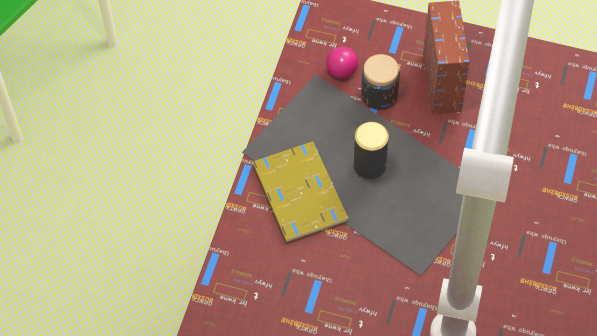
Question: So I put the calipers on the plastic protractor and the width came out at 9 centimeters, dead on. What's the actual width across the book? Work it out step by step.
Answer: Depth: about 286.5 cm
Opposite edges: (270, 204), (330, 178)
Size in the image = sqrt((330 - 270)^2 + (204 - 178)^2) = 65 px
Focal length: about 1430 px
True size = depth * size in the image / focal length = 286.5 * 65 / 1430 = 13.0 cm
